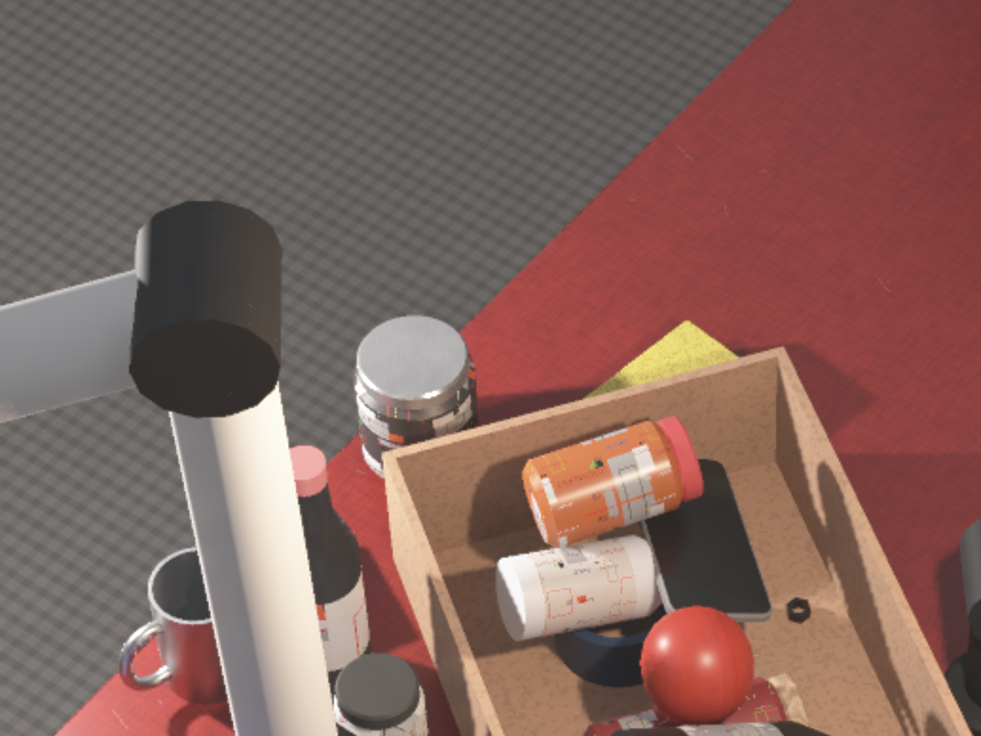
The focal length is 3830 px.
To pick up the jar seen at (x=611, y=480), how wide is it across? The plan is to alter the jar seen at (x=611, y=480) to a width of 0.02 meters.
0.06 meters

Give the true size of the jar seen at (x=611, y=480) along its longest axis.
0.12 meters

